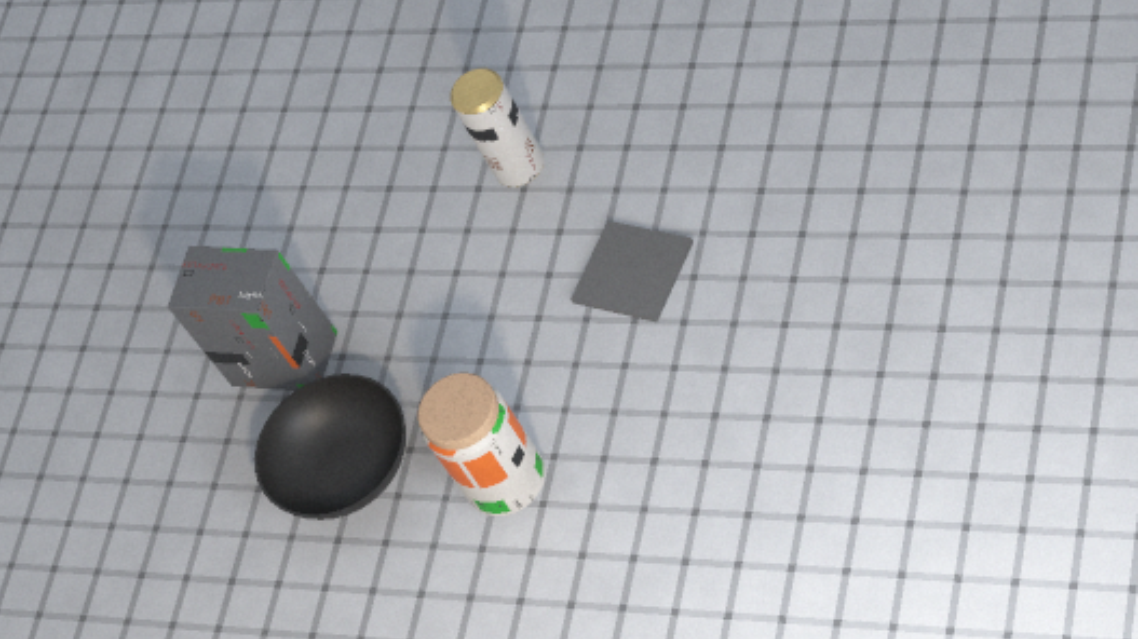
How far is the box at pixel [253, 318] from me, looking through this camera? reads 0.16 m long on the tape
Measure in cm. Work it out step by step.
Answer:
True size = 16.0 cm (given)
Endpoints: (196, 246), (306, 382)
Size in the image = √((306 - 196)² + (382 - 246)²) = 175 px
Focal length ≈ 2820 px
Distance from the camera = focal length × true size / size in the image = 2820 × 16.0 / 175 = 257.8 cm
